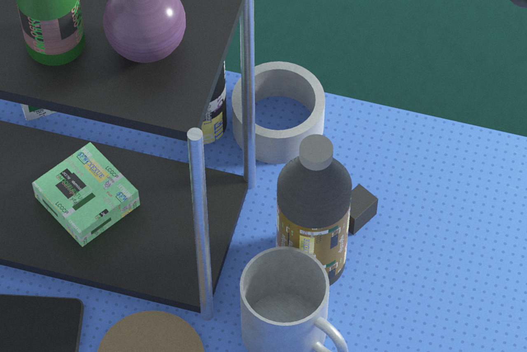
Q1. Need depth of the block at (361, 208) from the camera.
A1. Approx. 1.53 m.

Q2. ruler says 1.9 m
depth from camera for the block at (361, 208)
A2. 1.9 m.

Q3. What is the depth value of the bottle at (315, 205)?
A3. Approx. 1.73 m.

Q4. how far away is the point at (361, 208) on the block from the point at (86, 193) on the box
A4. Approx. 0.34 m.

